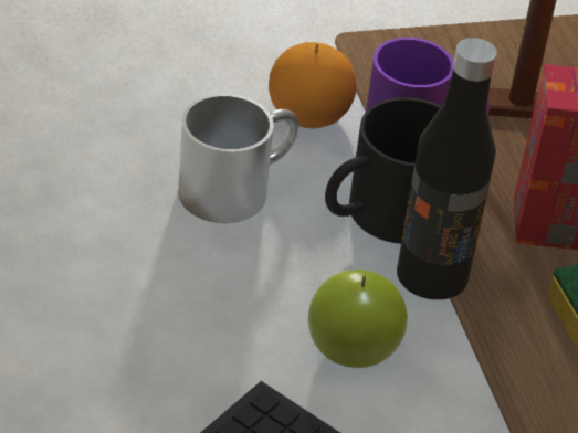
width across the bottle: 0.06 m
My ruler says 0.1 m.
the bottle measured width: 0.1 m
